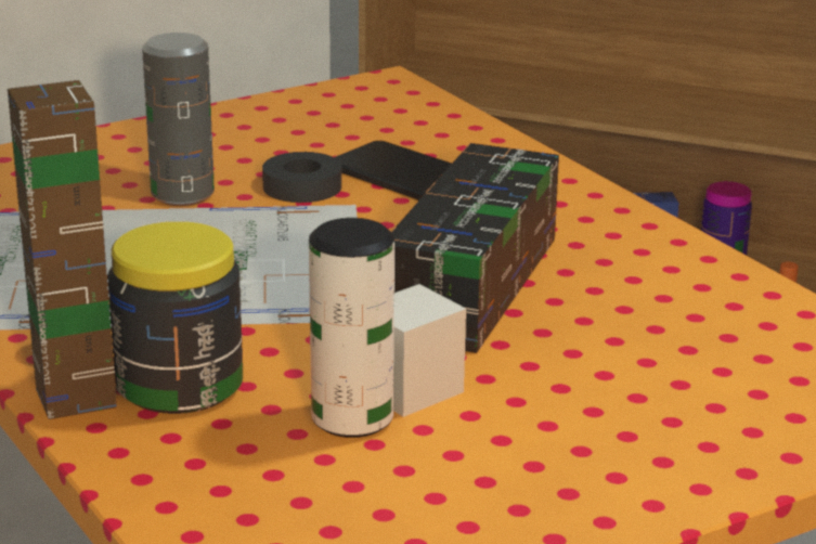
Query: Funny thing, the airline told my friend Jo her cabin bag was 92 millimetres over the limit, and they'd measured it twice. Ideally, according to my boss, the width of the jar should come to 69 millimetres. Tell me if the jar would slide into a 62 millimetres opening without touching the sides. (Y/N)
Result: N
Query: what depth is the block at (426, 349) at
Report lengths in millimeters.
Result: That's 1163 millimetres.
